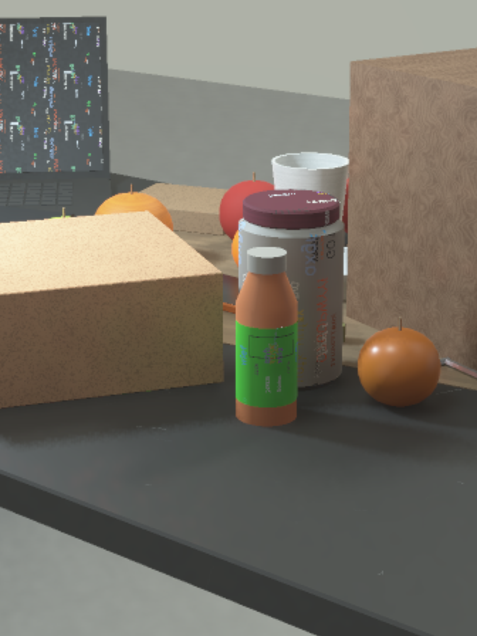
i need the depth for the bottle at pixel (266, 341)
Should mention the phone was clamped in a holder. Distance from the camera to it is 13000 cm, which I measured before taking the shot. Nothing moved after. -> Roughly 114.8 cm. The 13000 cm figure must have the wrong number or unit.
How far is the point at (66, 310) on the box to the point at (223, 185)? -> 412.3 cm
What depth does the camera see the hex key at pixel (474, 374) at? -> Around 126.3 cm.
